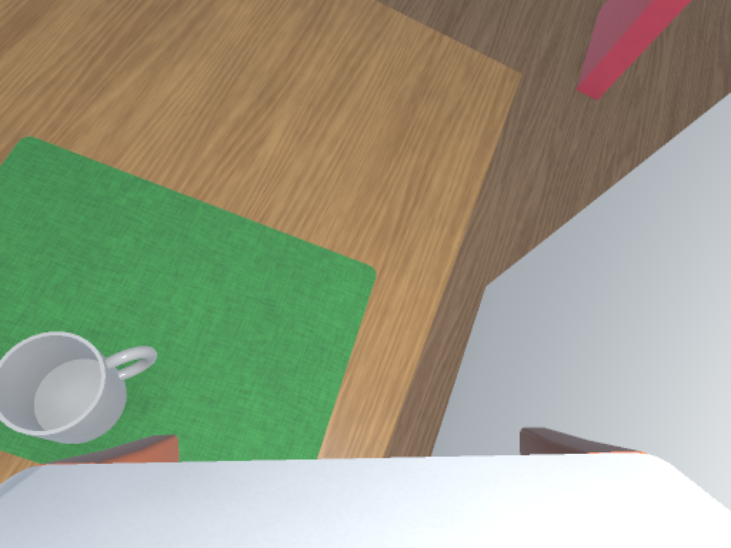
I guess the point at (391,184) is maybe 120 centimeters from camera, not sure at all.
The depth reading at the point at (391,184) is 64.2 centimeters.
